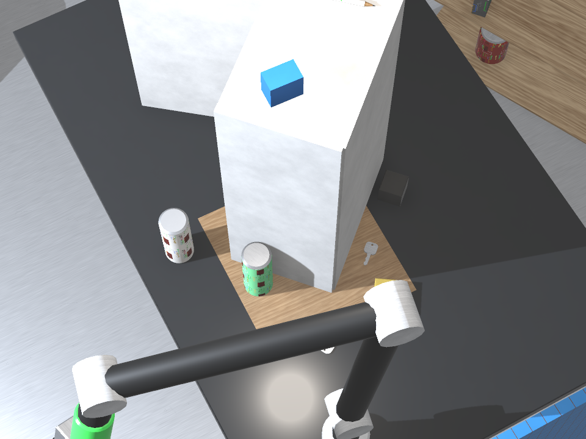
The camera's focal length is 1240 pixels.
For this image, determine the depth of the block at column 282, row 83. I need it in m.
The depth at the block at column 282, row 83 is 1.75 meters.

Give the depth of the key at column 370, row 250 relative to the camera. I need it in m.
Along the camera's viewing axis, the key at column 370, row 250 is 2.29 meters out.

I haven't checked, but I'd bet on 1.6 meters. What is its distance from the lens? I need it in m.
The camera is separated from the key at column 370, row 250 by 2.29 meters.

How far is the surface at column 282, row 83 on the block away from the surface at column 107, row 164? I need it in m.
The distance from the surface at column 282, row 83 on the block to the surface at column 107, row 164 is 0.71 meters.

